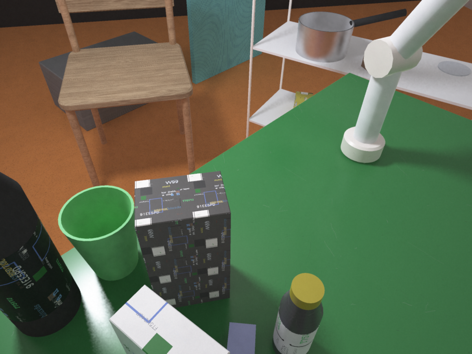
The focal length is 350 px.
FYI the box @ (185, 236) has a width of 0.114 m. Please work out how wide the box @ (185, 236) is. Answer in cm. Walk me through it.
Real size ~ 11.4 cm (as stated)
No estimate is needed, so the answer is 11.4 cm.
